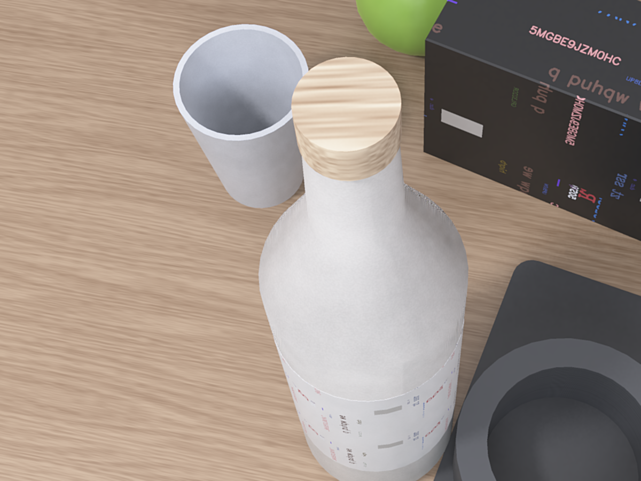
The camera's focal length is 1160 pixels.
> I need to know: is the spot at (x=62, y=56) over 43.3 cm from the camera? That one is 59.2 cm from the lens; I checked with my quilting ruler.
yep
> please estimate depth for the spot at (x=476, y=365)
50.7 cm
